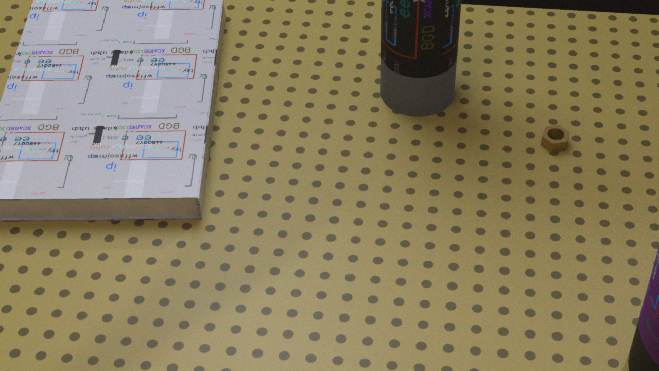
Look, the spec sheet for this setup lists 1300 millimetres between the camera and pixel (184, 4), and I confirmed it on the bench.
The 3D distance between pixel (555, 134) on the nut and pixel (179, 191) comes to 393 millimetres.
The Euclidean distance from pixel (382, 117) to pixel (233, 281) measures 268 millimetres.
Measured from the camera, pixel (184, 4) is 1300 millimetres away.
